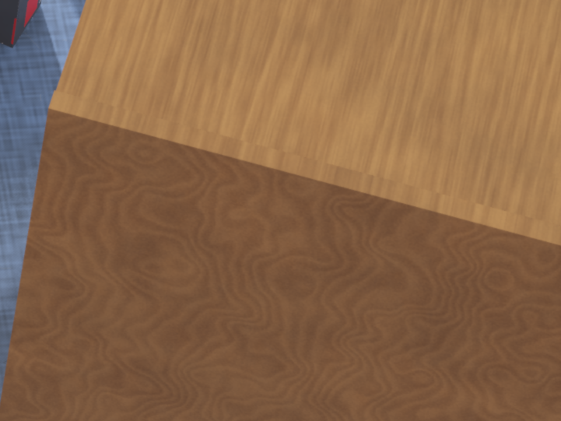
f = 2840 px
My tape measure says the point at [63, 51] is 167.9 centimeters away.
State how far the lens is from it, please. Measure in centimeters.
167.9 cm

